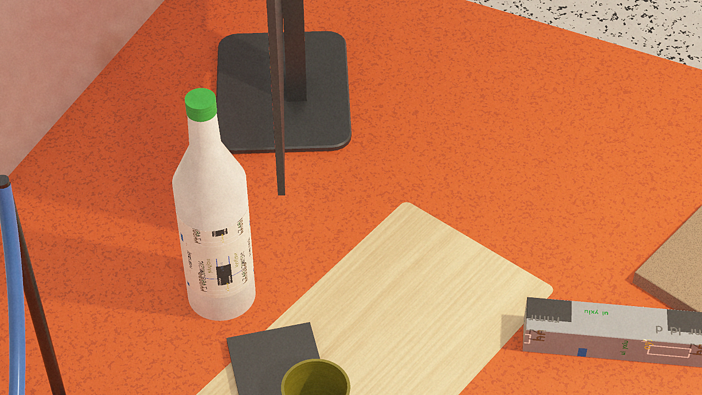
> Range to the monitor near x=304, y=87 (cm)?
174 cm.
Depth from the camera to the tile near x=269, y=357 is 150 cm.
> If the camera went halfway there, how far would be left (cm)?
75 cm.
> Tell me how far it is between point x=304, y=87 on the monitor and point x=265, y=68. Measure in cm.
8 cm.
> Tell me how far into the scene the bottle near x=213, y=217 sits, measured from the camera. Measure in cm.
142 cm.
